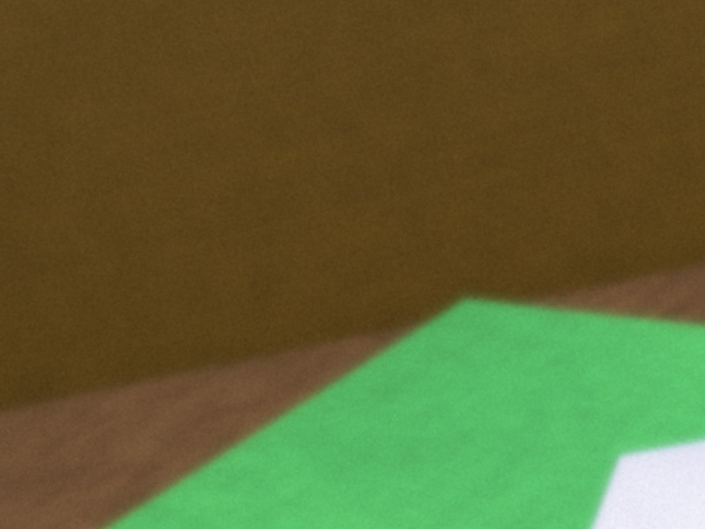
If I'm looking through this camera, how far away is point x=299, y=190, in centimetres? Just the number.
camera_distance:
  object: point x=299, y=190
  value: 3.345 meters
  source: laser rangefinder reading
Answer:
334.5
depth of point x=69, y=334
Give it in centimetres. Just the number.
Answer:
352.8
